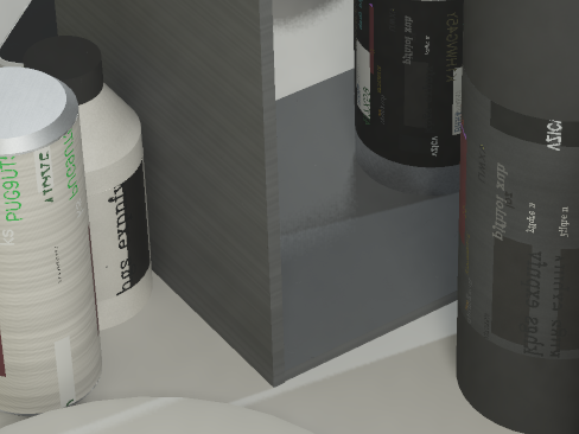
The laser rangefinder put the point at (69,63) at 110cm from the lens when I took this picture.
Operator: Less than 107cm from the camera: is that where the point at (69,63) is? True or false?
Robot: false
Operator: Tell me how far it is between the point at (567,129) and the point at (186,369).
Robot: 22.8cm
